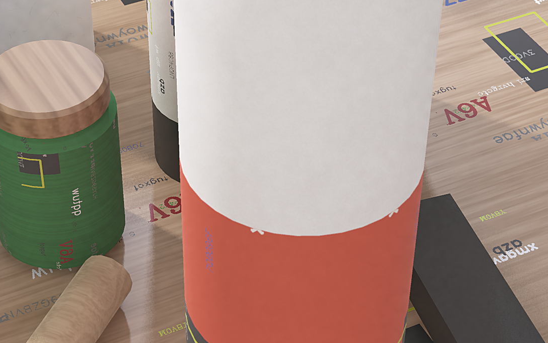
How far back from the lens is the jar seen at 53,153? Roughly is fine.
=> about 0.62 m
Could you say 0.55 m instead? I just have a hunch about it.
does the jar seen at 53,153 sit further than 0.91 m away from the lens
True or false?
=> false
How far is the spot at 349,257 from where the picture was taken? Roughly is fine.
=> about 0.49 m
